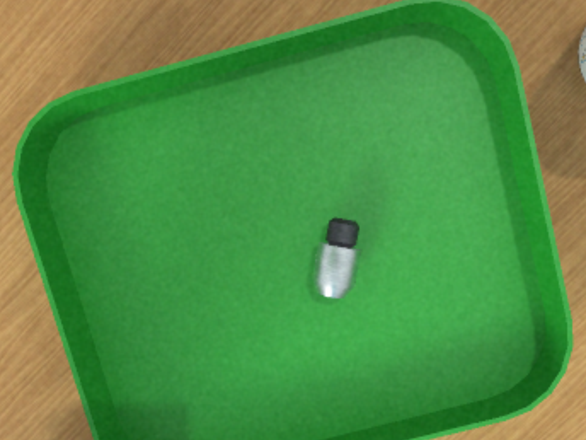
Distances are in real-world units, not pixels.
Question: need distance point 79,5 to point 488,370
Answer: 0.287 m

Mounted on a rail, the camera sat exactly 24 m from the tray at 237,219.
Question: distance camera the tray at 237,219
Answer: I think there's been a mix-up: it looks like 0.316 m, not 24 m.

